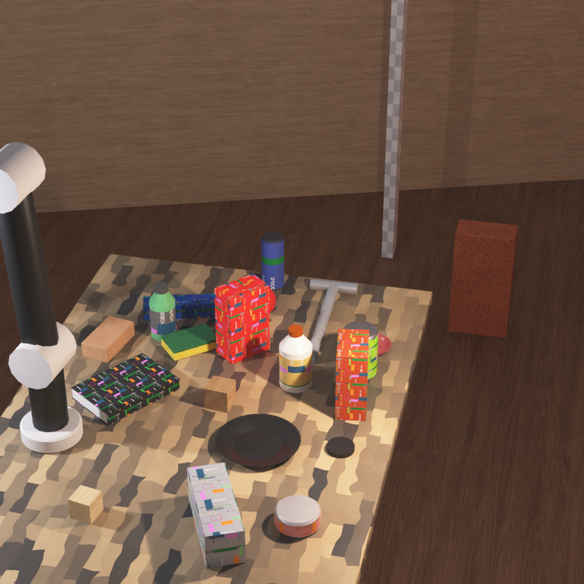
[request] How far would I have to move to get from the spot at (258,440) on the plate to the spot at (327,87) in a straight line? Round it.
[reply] 9 feet
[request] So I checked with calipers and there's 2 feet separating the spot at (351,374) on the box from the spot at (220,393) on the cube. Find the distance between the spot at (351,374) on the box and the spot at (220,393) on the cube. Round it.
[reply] 2 feet
